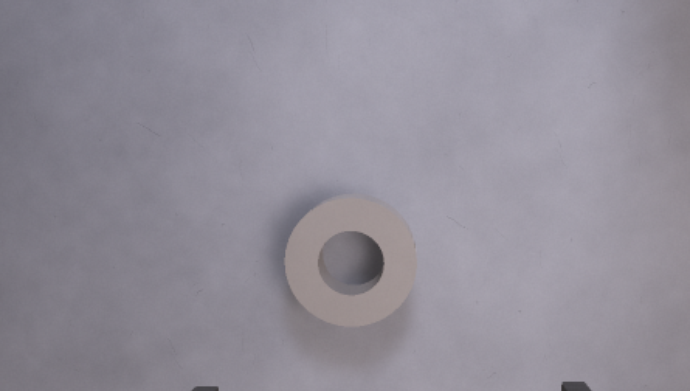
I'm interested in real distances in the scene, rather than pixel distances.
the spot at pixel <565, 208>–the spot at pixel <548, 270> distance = 3.4 cm
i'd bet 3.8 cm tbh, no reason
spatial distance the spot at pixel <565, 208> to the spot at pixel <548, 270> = 3.4 cm
